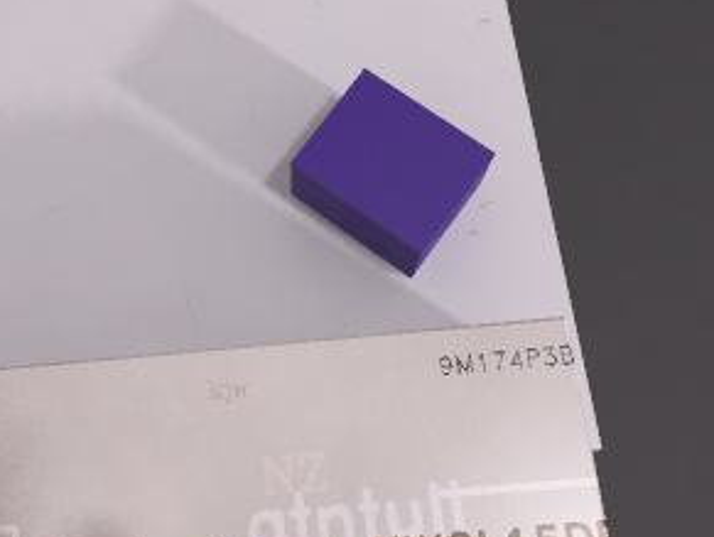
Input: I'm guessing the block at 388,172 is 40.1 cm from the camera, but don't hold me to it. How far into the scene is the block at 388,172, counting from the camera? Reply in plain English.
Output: In camera coordinates, the block at 388,172 has a depth of 30.1 cm.
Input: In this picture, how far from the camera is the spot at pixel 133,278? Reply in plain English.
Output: The spot at pixel 133,278 has a depth from the camera of 31.9 cm.
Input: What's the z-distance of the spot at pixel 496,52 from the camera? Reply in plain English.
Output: In camera coordinates, the spot at pixel 496,52 has a depth of 34.1 cm.
